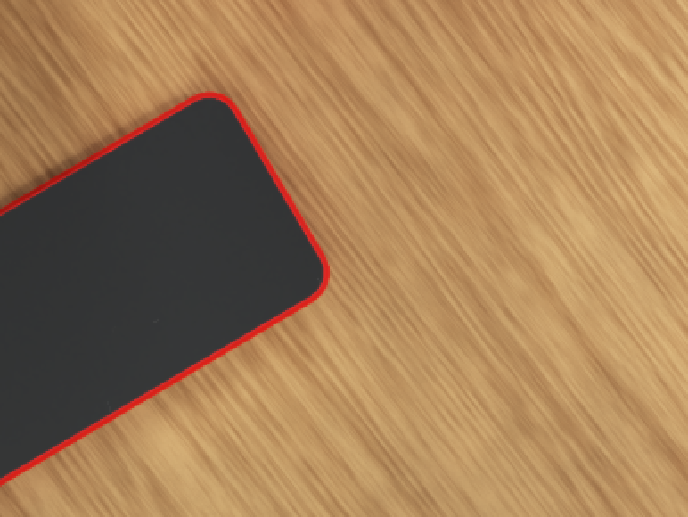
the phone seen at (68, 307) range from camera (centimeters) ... 101.1
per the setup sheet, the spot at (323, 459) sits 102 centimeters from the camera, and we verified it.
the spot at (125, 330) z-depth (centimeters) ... 101.1
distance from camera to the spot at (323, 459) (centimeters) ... 102
